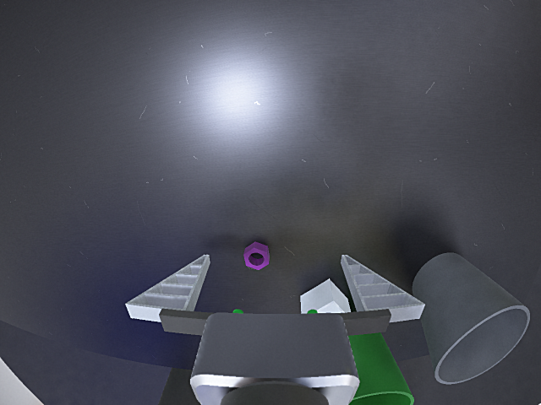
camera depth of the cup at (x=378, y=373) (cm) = 17.5
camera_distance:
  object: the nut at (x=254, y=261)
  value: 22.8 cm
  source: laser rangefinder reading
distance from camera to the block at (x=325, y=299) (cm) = 21.5
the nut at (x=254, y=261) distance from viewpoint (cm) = 22.8
